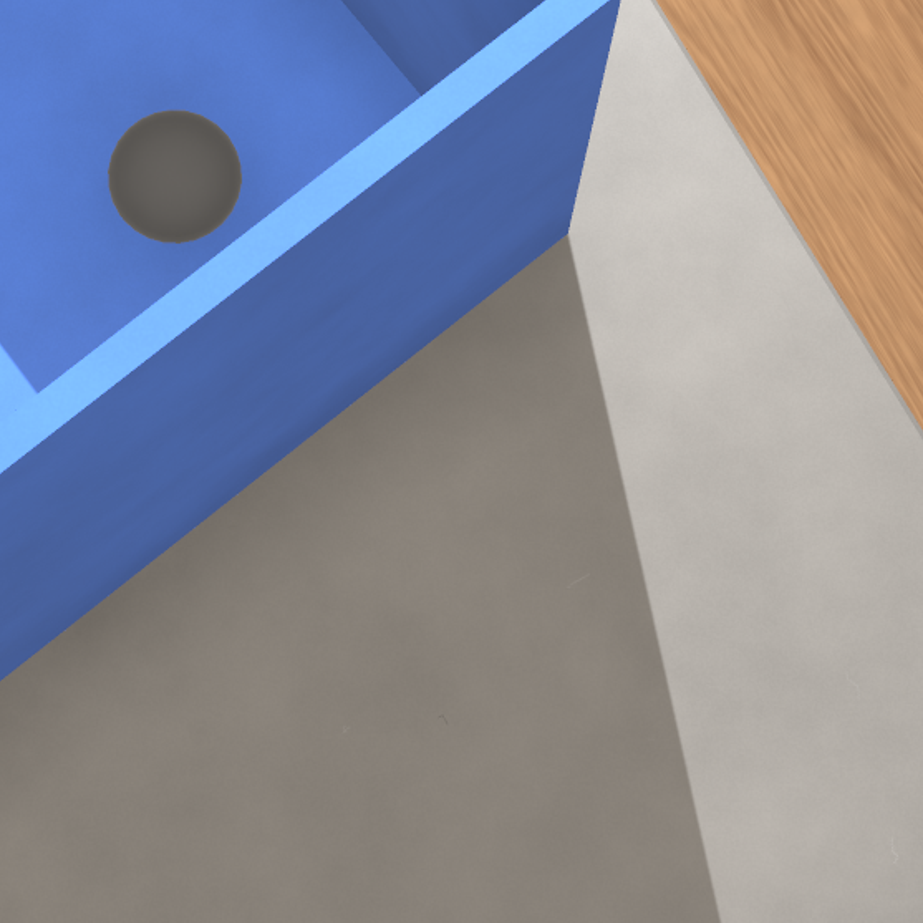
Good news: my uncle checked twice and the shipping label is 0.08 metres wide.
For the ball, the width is 0.04 metres.
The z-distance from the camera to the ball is 0.58 metres.
